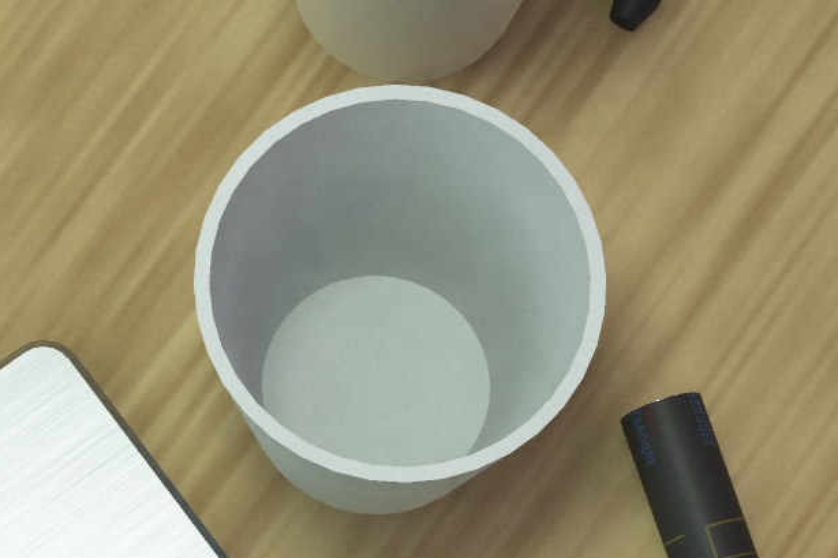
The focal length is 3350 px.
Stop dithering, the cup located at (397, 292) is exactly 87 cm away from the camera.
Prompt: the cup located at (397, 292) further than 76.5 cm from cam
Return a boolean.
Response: true

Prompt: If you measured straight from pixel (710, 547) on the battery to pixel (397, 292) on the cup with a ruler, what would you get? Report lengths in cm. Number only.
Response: 10.5

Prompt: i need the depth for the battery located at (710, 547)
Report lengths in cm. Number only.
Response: 83.8

